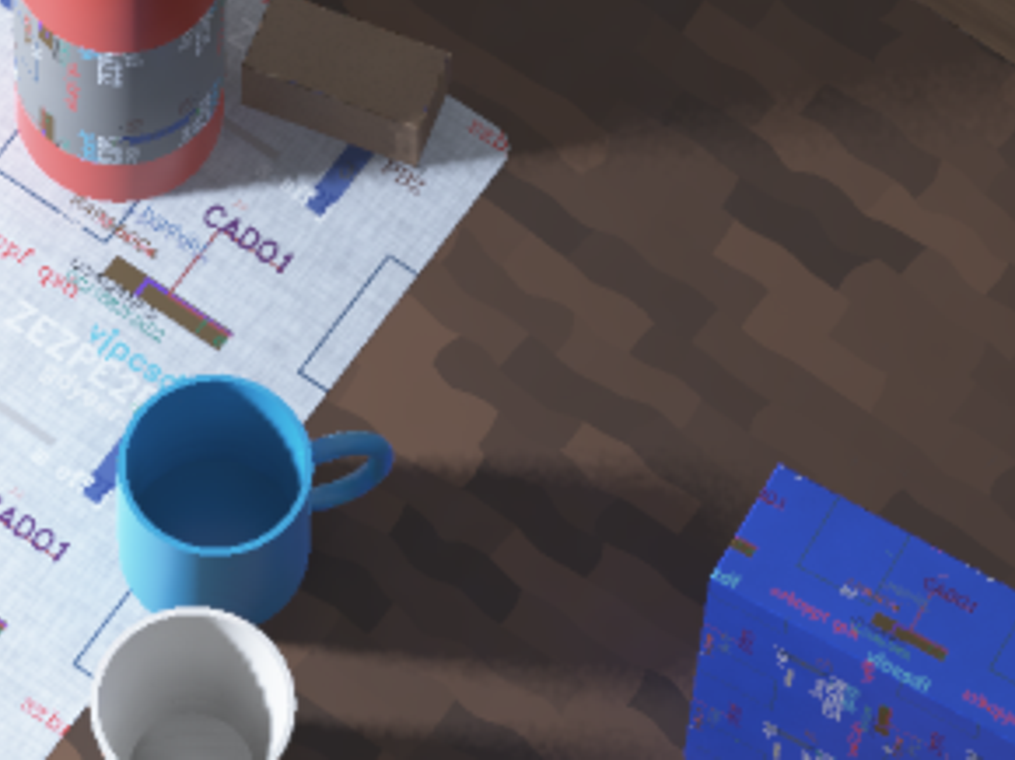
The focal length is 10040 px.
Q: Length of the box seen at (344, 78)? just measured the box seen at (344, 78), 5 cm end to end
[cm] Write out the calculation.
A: True size ≈ 5.0 cm (your figure)
No estimate is needed, so the answer is 5.0 cm.
